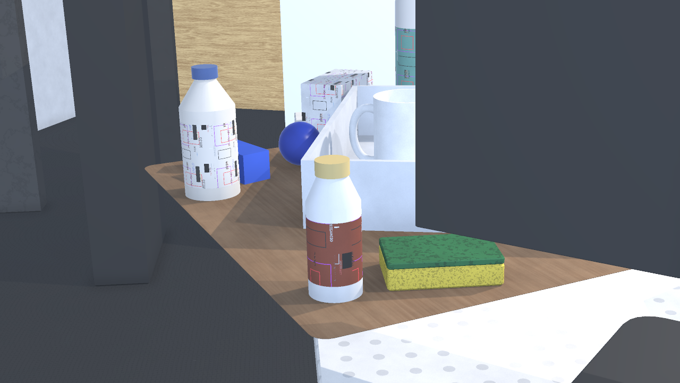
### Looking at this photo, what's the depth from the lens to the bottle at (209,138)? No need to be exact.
106cm

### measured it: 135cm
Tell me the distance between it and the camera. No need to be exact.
135cm

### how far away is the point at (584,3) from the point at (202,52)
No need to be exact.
505cm

